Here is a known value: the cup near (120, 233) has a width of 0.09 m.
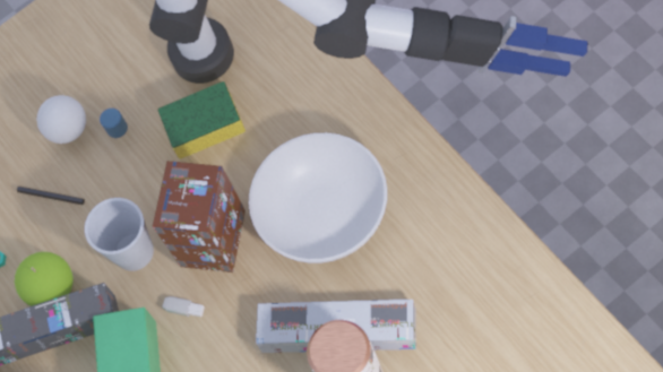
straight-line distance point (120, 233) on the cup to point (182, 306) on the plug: 0.12 m
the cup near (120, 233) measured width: 0.09 m
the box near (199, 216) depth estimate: 1.68 m
